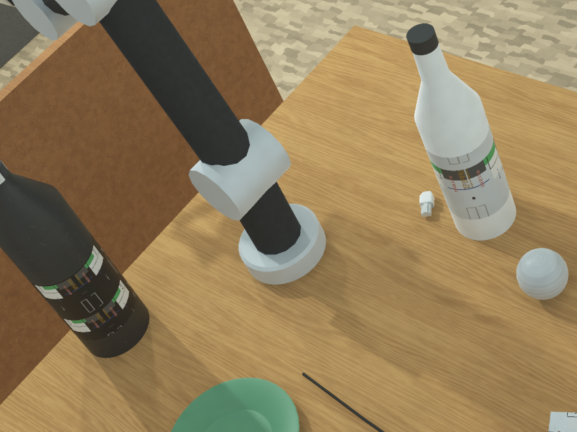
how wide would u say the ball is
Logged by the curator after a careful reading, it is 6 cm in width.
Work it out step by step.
True span = 6.0 cm (given)
So the width is 6.0 cm.
